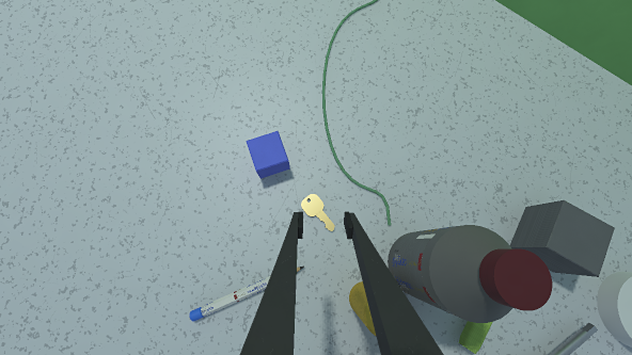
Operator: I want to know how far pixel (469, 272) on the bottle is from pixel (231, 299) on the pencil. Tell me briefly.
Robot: Close to 196 mm.
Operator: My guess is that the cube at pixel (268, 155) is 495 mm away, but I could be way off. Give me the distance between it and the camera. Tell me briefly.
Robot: Roughly 271 mm.
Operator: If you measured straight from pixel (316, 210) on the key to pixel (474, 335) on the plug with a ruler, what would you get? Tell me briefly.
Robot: Roughly 177 mm in a straight line.
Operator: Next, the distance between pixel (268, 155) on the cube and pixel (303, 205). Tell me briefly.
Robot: Somewhere around 61 mm.
